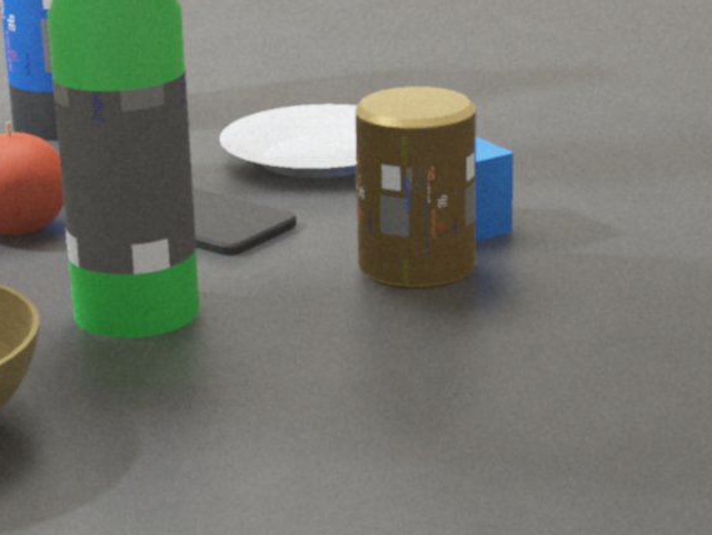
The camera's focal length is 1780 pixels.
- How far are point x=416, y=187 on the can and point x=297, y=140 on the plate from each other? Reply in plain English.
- Somewhere around 308 millimeters.
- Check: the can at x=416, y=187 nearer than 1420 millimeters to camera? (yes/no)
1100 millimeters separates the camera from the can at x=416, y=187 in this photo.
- Yes
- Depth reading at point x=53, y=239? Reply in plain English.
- 1226 millimeters from the camera.
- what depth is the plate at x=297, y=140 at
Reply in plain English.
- It's 1401 millimeters away.
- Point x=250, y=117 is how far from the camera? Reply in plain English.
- That's 1411 millimeters.
